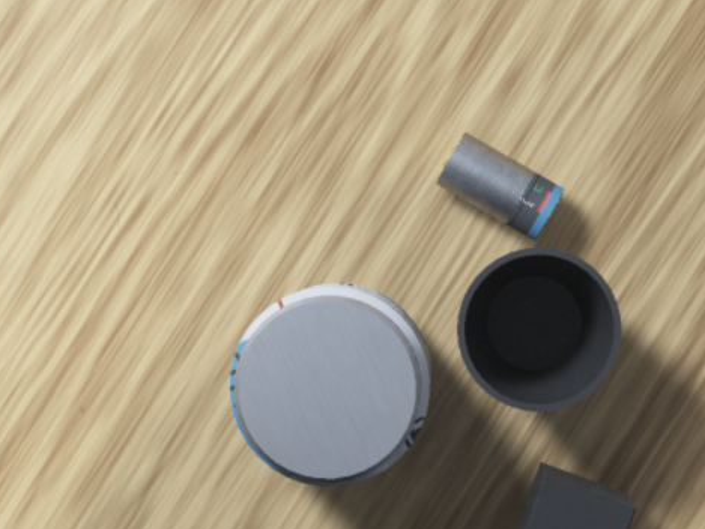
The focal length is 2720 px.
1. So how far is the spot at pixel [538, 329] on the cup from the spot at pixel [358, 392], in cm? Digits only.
12.5
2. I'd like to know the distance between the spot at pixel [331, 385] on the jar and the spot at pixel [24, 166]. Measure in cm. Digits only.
19.5
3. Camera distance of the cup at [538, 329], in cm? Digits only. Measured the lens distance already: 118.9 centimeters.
118.9
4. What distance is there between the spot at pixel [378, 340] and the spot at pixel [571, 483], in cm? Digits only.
11.1
